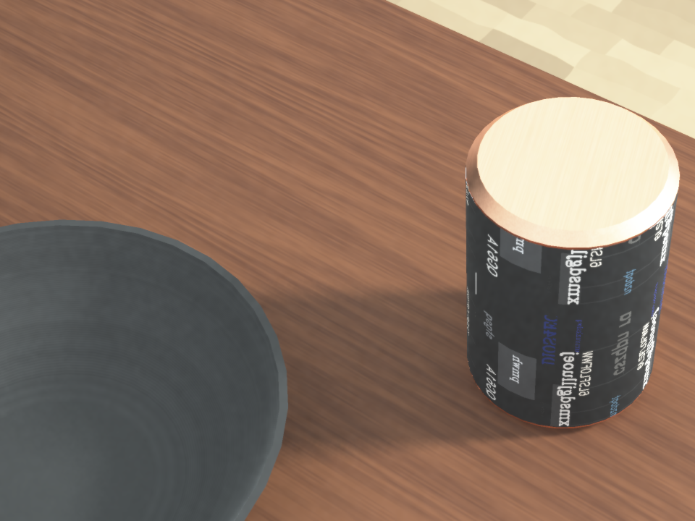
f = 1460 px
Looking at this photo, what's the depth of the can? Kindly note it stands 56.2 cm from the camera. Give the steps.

Distance: about 56.2 cm (as stated)
No estimate is needed, so the answer is 56.2 cm.
